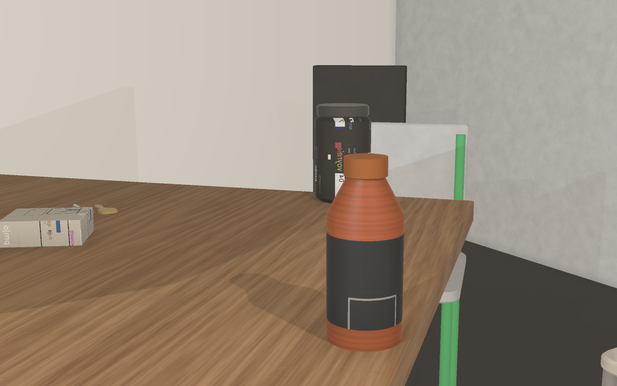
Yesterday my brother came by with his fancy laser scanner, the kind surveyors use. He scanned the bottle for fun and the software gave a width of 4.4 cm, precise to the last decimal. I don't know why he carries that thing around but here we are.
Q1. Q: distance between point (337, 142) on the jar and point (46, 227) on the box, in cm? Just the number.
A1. 32.2

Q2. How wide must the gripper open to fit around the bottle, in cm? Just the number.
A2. 4.4

